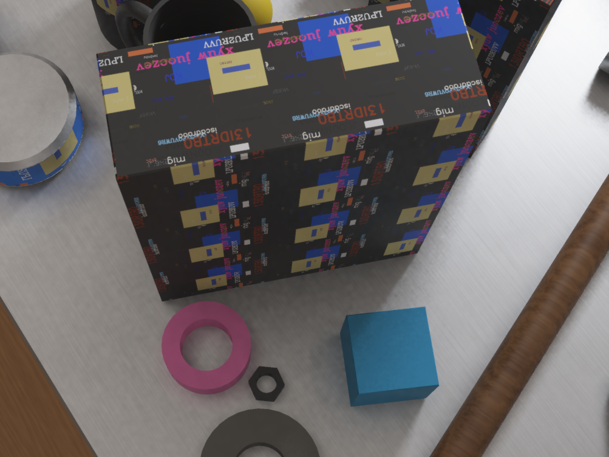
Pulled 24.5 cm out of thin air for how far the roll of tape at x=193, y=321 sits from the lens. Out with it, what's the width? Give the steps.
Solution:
Depth ≈ 57.2 cm
Edges: (161, 347), (251, 347)
Apparent span = 251 - 161 = 90 px
Focal length ≈ 950 px
Actual span = depth × apparent span / focal length = 57.2 × 90 / 950 = 5.4 cm
